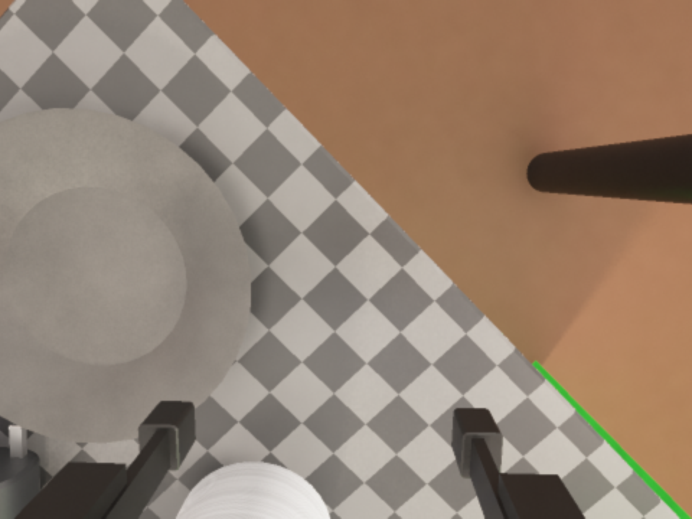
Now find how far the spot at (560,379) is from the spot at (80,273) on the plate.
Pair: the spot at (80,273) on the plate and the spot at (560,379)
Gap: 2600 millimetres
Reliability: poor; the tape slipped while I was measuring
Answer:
Approximately 1219 millimetres.
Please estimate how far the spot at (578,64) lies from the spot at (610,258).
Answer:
Somewhere around 447 millimetres.
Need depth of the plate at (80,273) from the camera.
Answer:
It's roughly 260 millimetres from the lens.
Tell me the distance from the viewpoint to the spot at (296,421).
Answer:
Its depth is about 275 millimetres.
